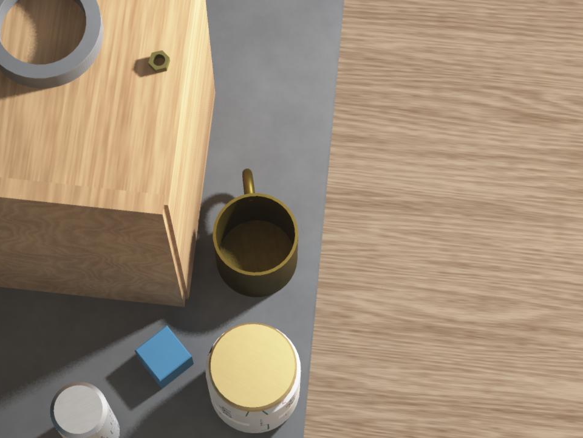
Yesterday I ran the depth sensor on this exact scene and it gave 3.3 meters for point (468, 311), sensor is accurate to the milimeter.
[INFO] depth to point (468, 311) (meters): 3.3
